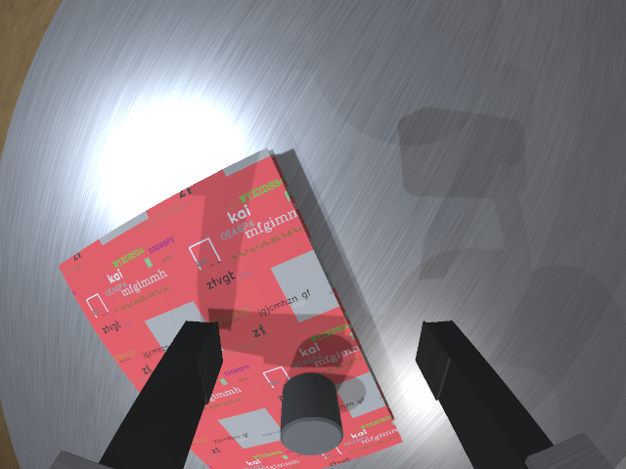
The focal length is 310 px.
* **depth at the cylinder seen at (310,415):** 12.4 centimeters
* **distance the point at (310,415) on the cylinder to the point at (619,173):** 28.3 centimeters
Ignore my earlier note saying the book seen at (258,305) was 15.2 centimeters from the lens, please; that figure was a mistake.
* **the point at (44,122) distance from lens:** 14 centimeters
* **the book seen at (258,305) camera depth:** 14.7 centimeters
